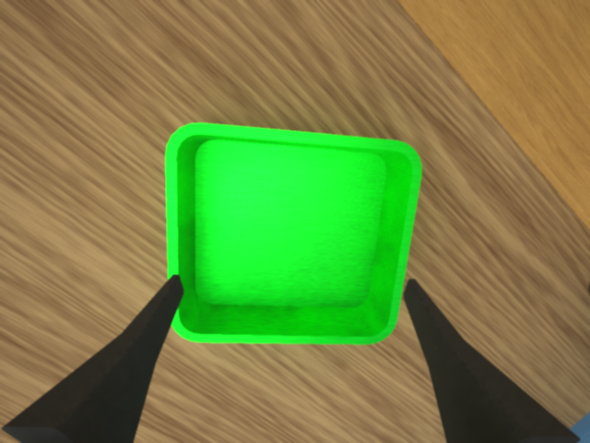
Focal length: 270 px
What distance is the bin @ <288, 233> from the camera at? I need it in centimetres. Seen from the camera, the bin @ <288, 233> lies at a depth of 27.4 cm.
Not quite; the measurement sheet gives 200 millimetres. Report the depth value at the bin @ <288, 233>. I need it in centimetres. The camera is separated from the bin @ <288, 233> by 20 cm.
